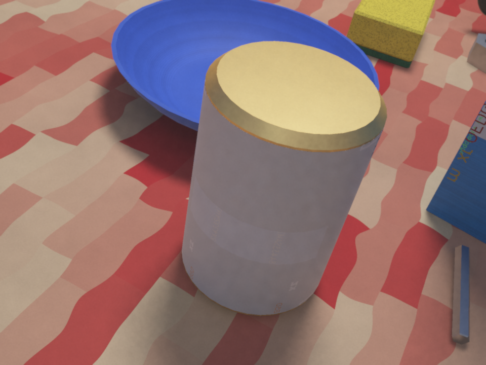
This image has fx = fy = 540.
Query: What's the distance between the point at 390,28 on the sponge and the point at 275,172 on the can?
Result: 31.5 centimeters
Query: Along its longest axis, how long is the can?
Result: 12.5 centimeters
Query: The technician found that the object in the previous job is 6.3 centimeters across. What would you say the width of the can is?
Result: 7 centimeters
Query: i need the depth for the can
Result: 19.9 centimeters
